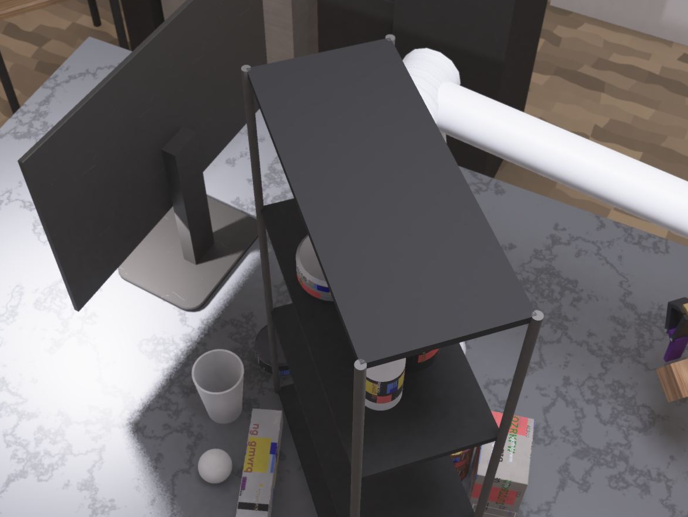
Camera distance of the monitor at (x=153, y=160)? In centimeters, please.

144.5

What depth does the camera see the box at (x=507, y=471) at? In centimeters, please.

126.7

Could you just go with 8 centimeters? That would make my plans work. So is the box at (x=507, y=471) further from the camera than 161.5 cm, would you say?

No

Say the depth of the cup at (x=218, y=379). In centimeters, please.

148.7

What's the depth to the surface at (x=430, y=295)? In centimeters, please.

82.6

